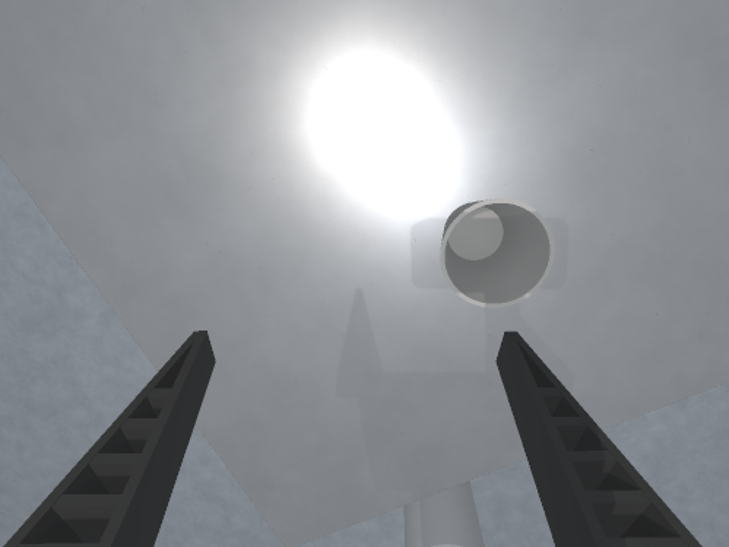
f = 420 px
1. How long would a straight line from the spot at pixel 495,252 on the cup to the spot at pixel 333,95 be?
~18.6 centimetres
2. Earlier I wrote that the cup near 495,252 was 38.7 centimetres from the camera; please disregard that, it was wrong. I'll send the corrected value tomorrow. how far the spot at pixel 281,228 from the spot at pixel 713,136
~35.6 centimetres
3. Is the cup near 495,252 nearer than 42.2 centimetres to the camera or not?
yes
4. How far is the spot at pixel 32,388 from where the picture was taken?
~146.5 centimetres
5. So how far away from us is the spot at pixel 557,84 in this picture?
~32.3 centimetres
